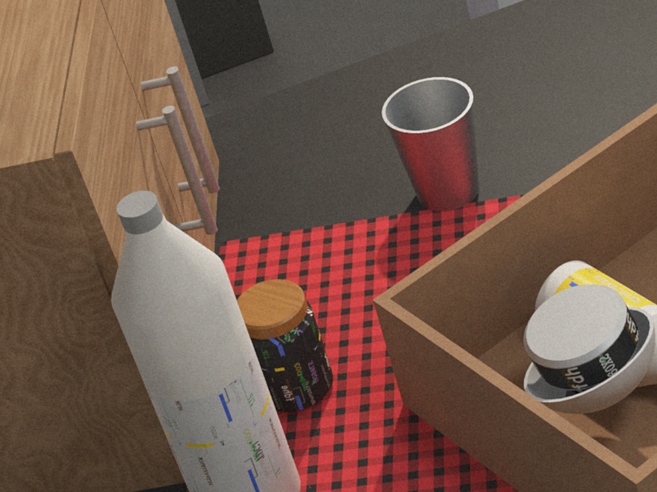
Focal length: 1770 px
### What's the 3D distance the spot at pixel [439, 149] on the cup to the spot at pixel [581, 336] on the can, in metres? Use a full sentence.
As the crow flies, the spot at pixel [439, 149] on the cup to the spot at pixel [581, 336] on the can is 0.33 m.

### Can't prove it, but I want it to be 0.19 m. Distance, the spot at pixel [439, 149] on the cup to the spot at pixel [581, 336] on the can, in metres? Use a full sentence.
As the crow flies, the spot at pixel [439, 149] on the cup to the spot at pixel [581, 336] on the can is 0.33 m.

